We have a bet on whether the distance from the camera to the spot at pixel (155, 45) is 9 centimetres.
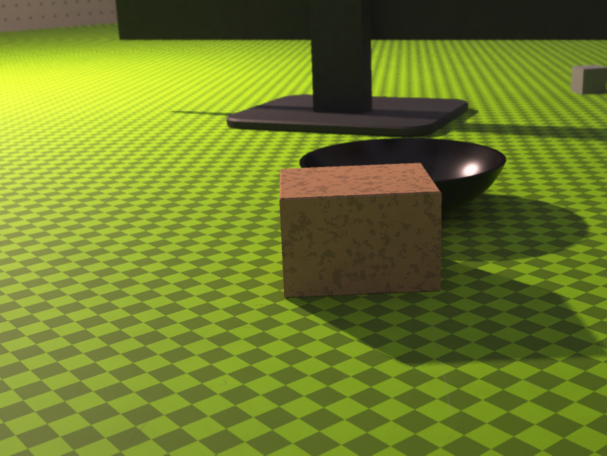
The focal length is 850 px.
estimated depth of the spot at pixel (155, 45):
185 centimetres
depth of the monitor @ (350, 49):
83 centimetres
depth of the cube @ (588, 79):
97 centimetres
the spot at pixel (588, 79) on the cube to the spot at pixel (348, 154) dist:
49 centimetres
